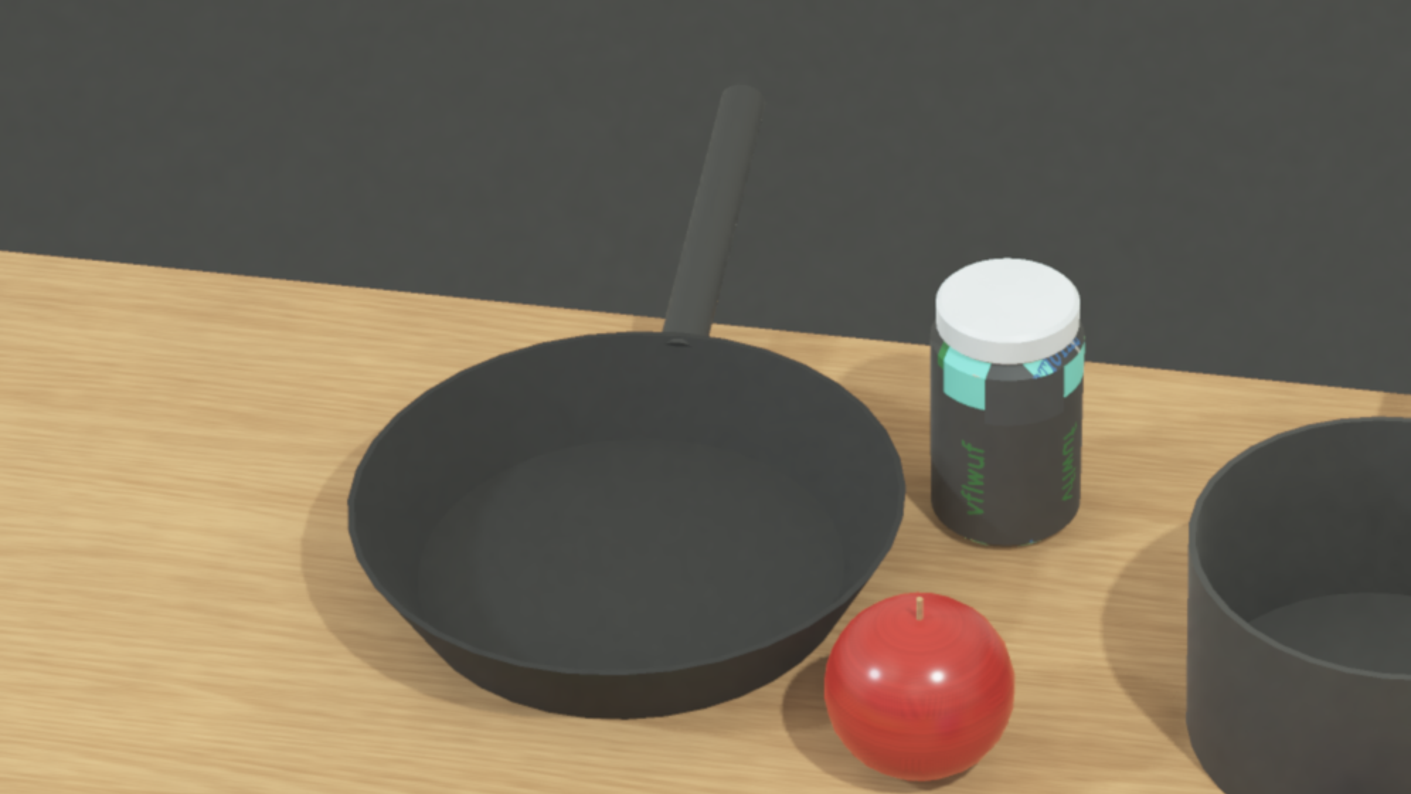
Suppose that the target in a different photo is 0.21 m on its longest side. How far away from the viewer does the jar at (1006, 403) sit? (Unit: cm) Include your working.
Real size ≈ 12.6 cm
Edges: (1007, 260), (1007, 546)
Size in the image = 546 − 260 = 286 px
Focal length ≈ 4050 px
Distance = focal length × real size / size in the image = 4050 × 12.6 / 286 = 178.4 cm
